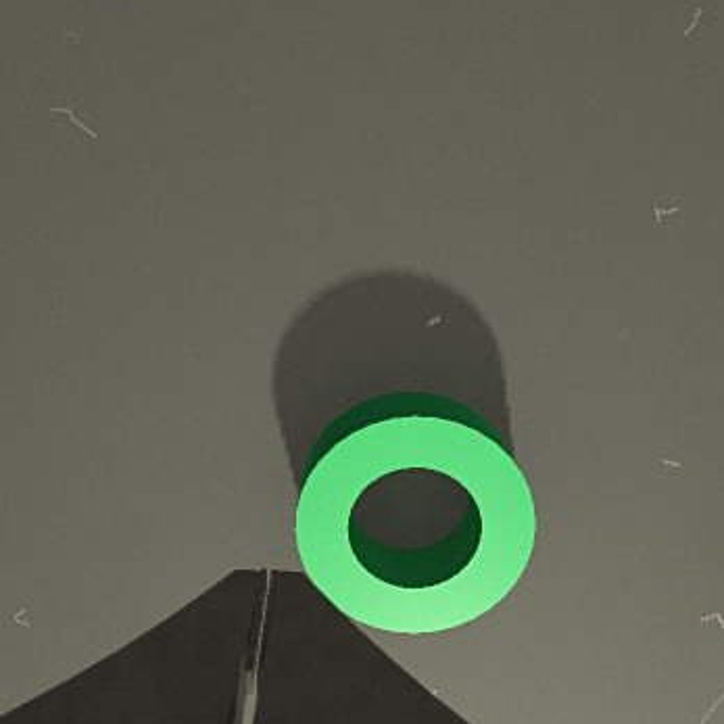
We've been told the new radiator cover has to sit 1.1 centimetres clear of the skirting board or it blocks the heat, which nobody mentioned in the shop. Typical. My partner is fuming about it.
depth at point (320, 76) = 16.9 centimetres
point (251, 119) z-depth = 17.2 centimetres
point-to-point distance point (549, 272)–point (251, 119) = 8 centimetres
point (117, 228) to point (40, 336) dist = 3.5 centimetres
